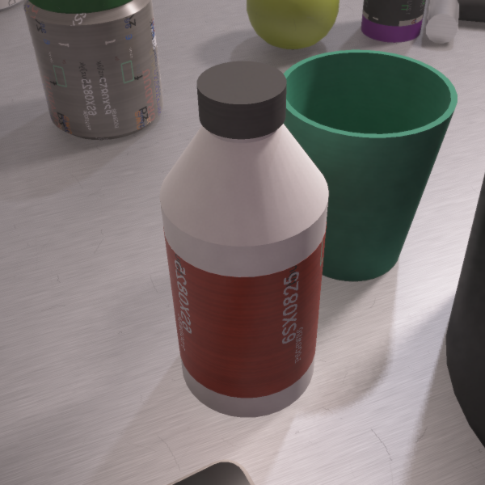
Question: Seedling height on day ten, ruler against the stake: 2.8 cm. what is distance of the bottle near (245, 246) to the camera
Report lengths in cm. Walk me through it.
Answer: Actual size ≈ 6.1 cm
Edge pixels: (165, 248), (325, 229)
Size in the image = √((325 - 165)² + (248 - 229)²) = 161 px
Focal length ≈ 650 px
Distance from the camera = focal length × actual size / size in the image = 650 × 6.1 / 161 = 24.6 cm
